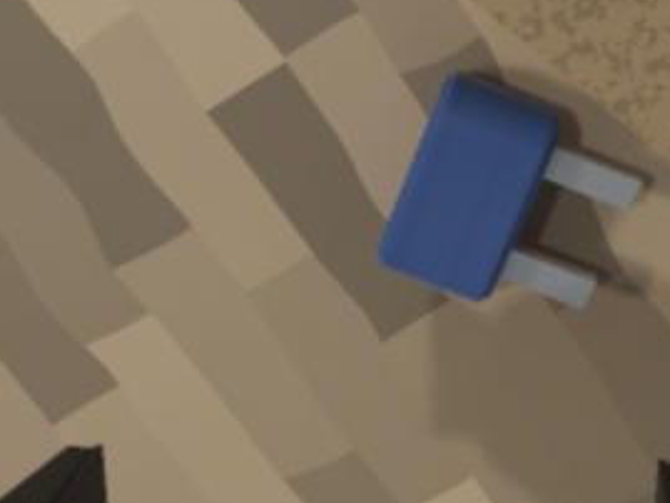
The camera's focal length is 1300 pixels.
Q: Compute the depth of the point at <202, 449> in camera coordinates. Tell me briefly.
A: It's 288 millimeters away.
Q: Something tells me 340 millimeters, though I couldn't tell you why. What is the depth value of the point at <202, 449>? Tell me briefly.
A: Its depth is about 288 millimeters.
